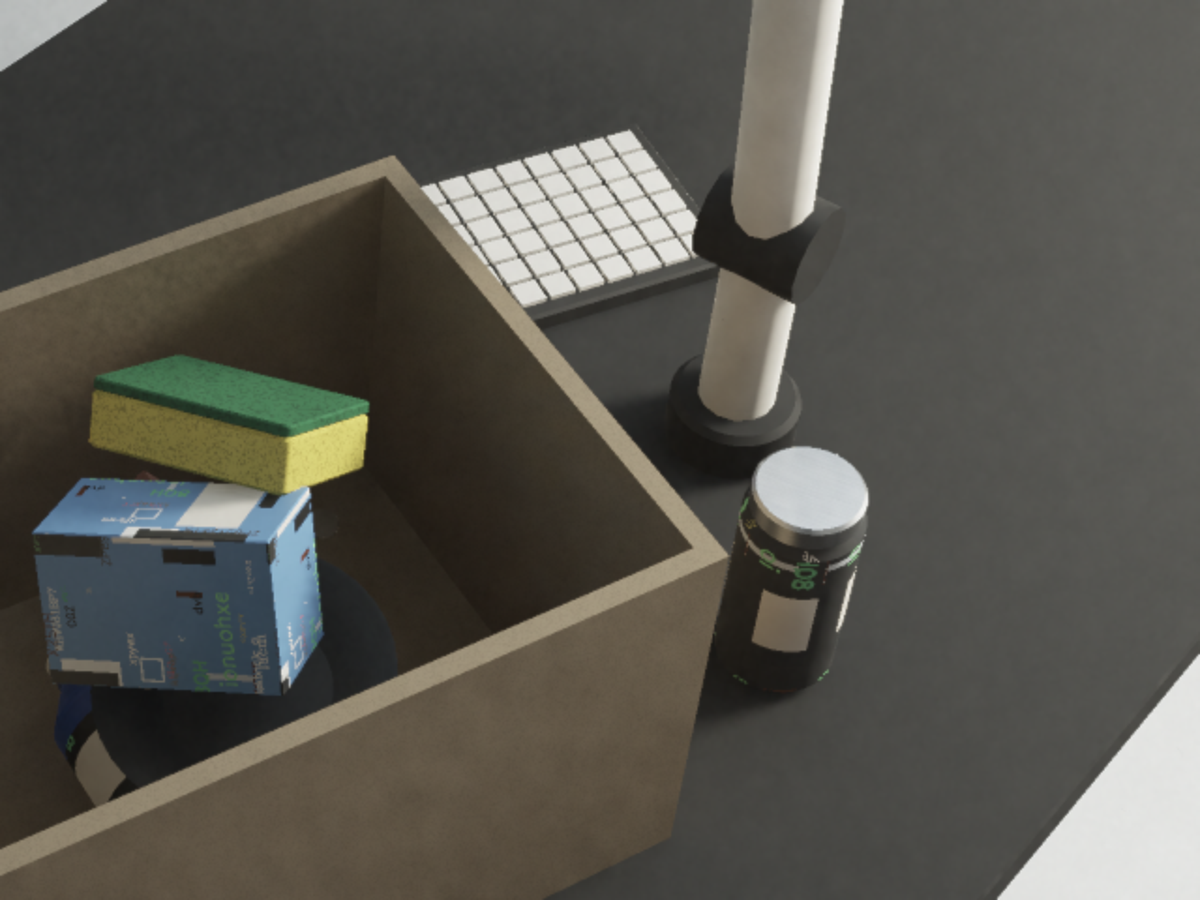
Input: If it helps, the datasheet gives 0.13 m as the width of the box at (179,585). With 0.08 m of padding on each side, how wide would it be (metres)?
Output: 0.29
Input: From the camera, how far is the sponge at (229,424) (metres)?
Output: 1.44
